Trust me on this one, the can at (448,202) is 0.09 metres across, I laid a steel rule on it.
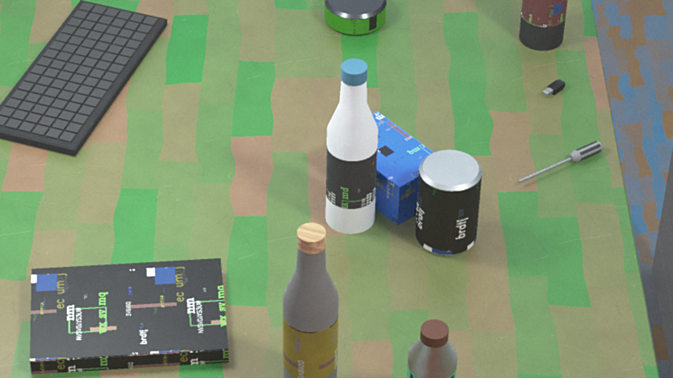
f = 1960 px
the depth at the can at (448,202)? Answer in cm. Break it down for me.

True span ~ 9.0 cm (as stated)
Edges: (417, 201), (478, 204)
Span in the image = sqrt((478 - 417)**2 + (204 - 201)**2) = 61 px
Depth = focal length * true span / span in the image = 1960 * 9.0 / 61 = 289.2 cm
